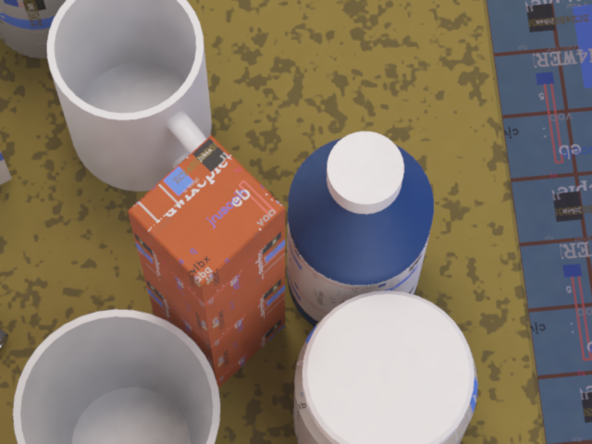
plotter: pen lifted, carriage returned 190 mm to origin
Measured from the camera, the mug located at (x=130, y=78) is 965 mm away.
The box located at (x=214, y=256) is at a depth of 749 mm.
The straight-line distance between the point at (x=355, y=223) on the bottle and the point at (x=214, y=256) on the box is 78 mm.
